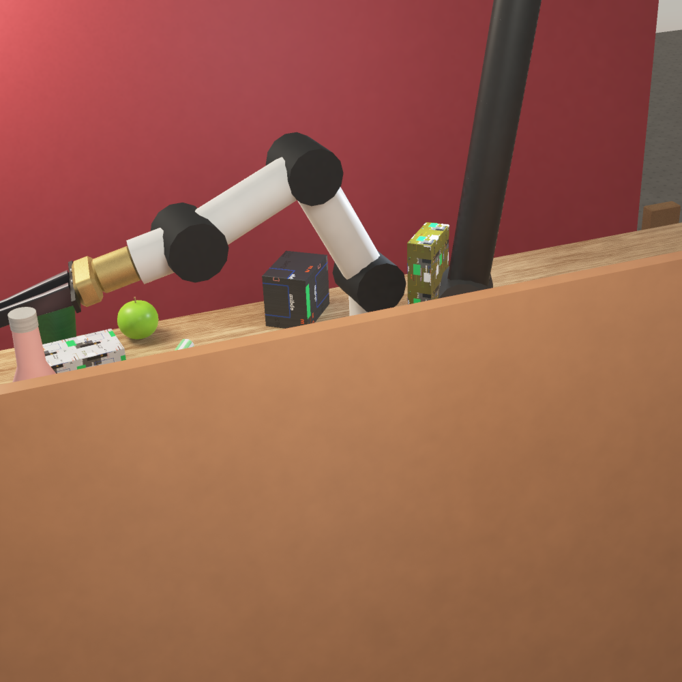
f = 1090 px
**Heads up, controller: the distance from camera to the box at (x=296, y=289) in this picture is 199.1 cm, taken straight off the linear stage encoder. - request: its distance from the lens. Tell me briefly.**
199.1 cm from the camera.

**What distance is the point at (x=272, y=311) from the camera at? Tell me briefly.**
203 cm.

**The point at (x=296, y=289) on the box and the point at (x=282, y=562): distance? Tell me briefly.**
68.8 cm

